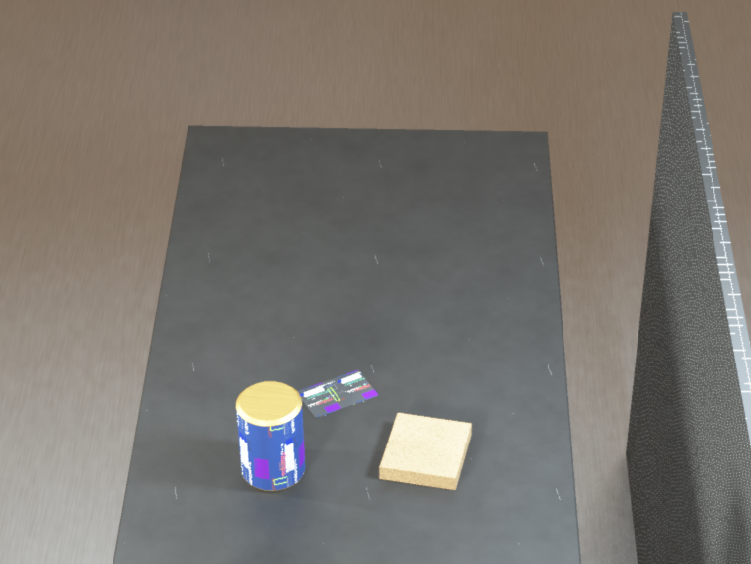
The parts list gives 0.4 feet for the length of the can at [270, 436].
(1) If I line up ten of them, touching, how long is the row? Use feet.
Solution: 4 feet
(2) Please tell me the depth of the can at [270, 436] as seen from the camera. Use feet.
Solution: 6.7 feet
